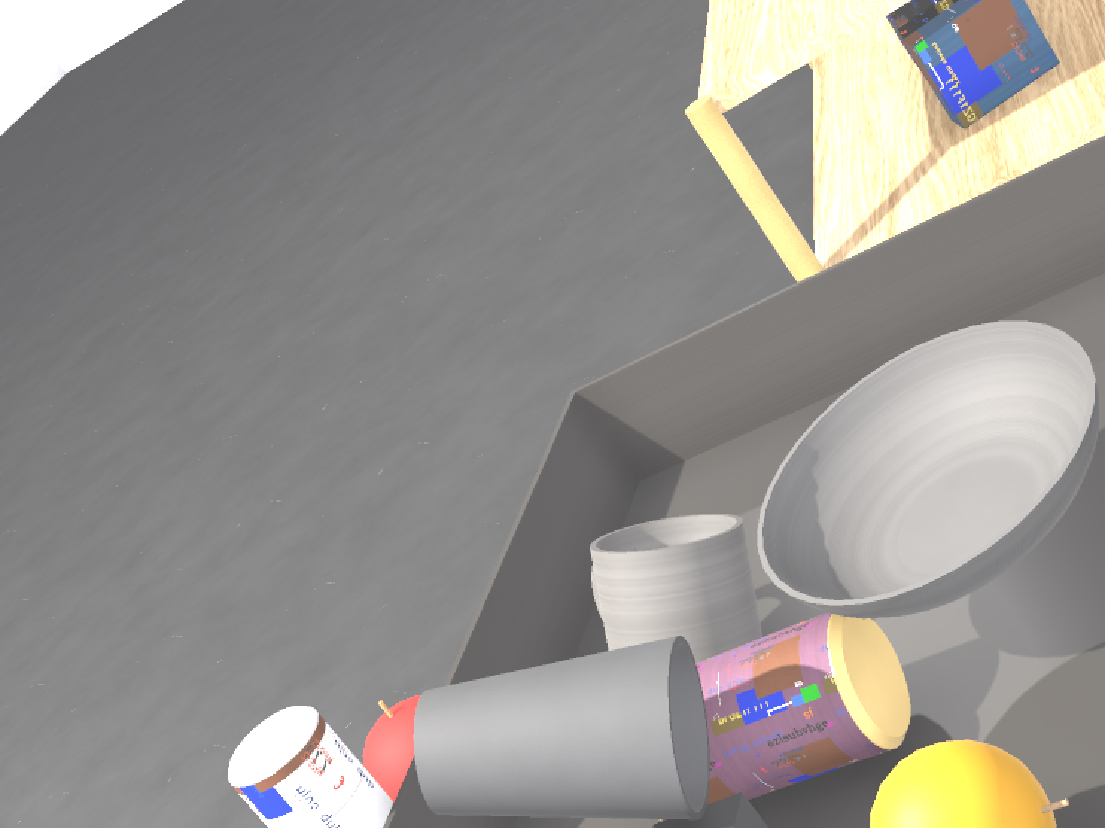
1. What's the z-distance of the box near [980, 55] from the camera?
~1482 mm
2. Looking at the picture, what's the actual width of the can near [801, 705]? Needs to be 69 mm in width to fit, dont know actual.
~64 mm
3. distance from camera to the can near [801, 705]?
~967 mm
